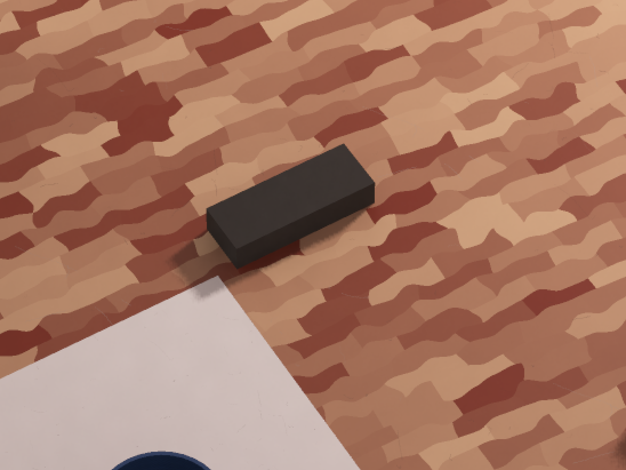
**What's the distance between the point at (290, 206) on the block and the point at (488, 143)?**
Straight line: 17 centimeters.

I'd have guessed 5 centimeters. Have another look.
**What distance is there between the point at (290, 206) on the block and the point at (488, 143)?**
The distance is about 17 centimeters.

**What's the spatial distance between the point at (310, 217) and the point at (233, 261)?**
That's roughly 7 centimeters.

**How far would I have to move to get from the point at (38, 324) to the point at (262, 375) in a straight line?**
Around 17 centimeters, point to point.

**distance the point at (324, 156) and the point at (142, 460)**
That's roughly 36 centimeters.

